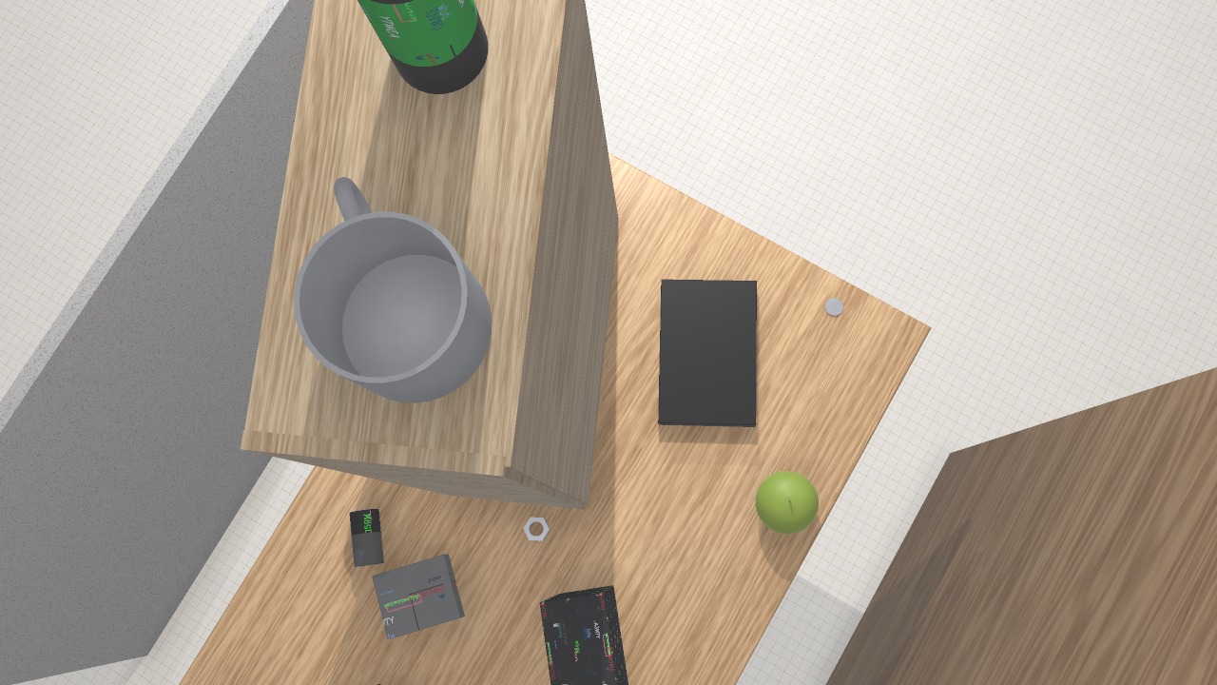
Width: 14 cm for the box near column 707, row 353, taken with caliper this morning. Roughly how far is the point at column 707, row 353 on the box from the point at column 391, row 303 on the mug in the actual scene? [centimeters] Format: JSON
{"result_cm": 82.9}

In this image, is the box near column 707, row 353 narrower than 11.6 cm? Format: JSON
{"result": false}

